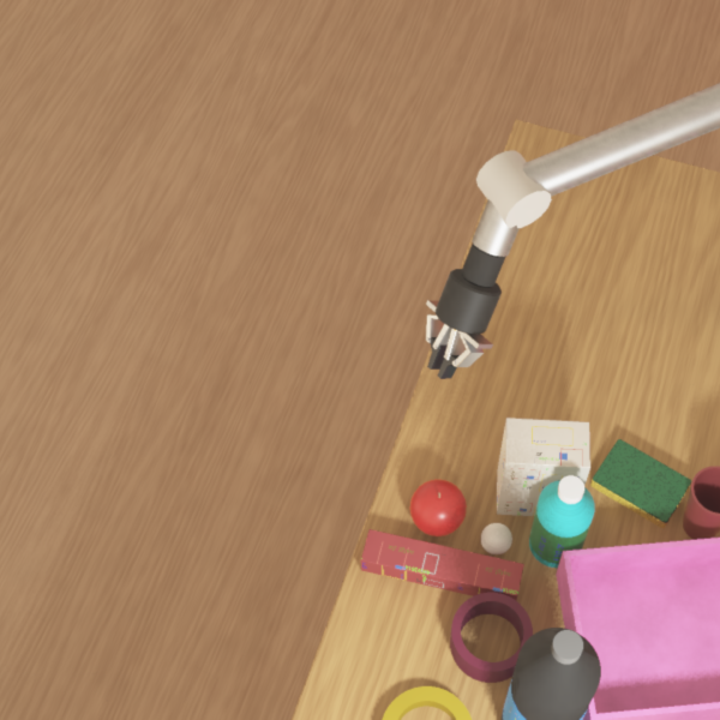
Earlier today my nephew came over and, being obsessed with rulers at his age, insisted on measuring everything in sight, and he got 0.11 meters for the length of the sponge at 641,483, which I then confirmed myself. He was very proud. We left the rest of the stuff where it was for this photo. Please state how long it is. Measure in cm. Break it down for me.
Physical span ≈ 11.0 cm (given)
So the length is 11.0 cm.
